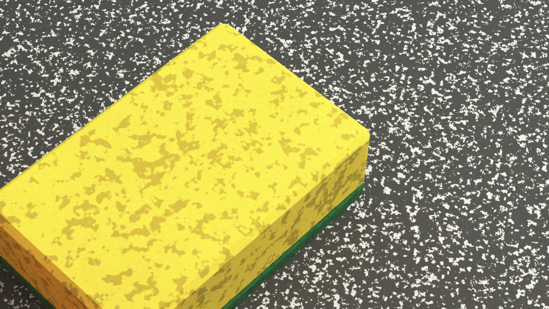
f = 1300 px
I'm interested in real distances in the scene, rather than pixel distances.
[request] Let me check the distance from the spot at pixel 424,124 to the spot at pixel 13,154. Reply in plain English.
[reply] The distance from the spot at pixel 424,124 to the spot at pixel 13,154 is 0.137 meters.
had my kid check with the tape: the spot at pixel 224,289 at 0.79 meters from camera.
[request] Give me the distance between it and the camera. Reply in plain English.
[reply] In camera coordinates, the spot at pixel 224,289 has a depth of 0.79 meters.
